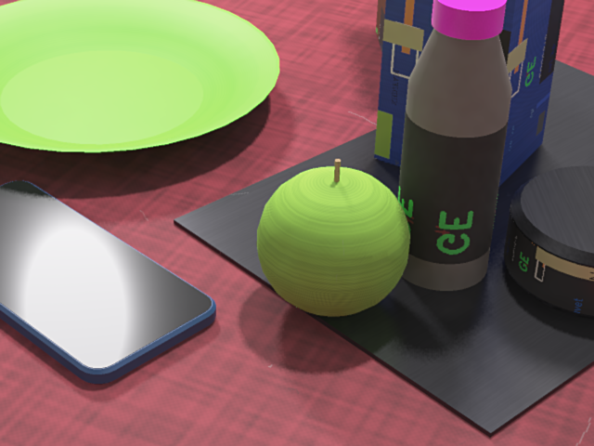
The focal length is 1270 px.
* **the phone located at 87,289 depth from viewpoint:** 57 cm
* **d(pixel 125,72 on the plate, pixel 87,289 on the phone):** 22 cm
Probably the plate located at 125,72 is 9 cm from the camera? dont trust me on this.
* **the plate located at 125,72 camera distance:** 76 cm
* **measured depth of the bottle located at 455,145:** 54 cm
